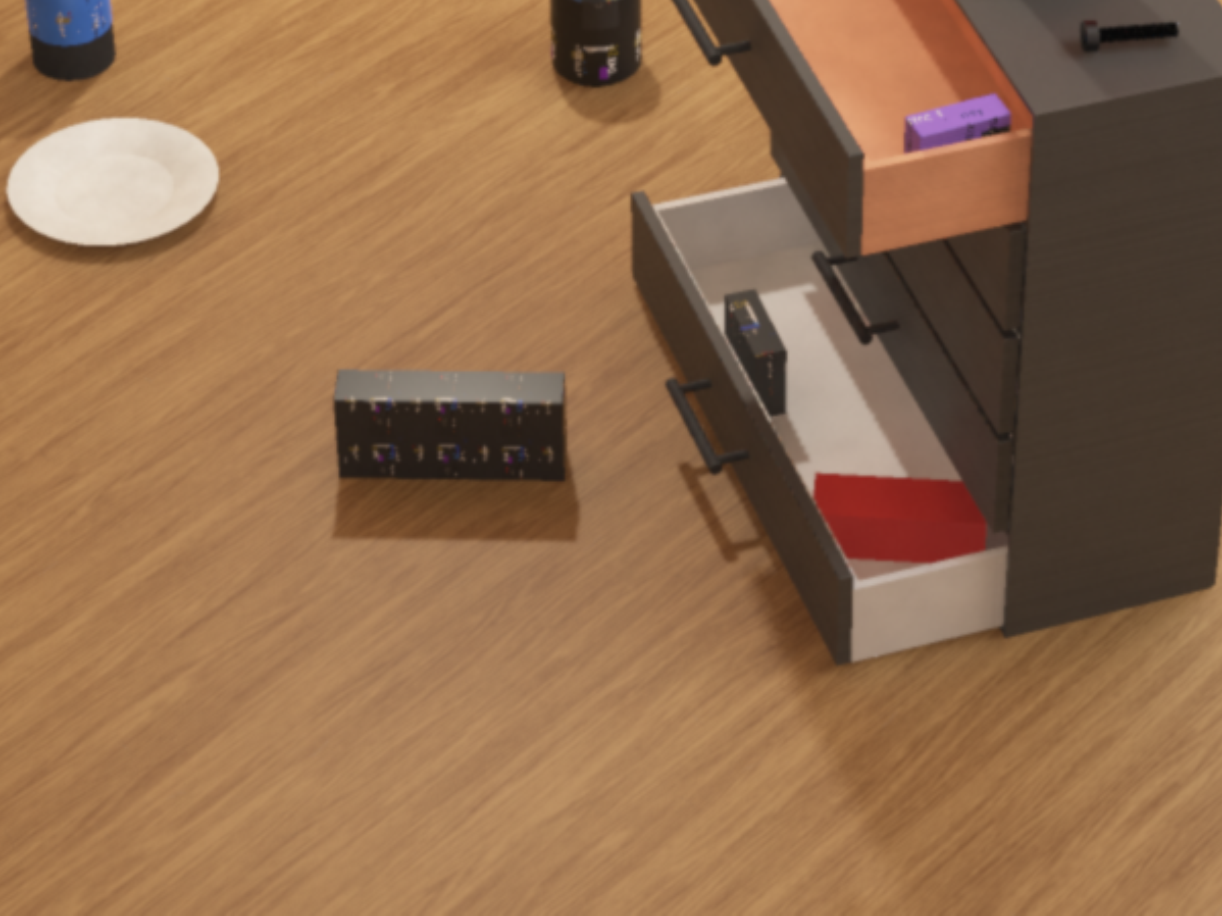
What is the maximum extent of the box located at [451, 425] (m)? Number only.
0.18
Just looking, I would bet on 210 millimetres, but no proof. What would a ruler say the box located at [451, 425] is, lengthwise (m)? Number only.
0.18
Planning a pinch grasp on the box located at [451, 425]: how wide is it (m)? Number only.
0.09
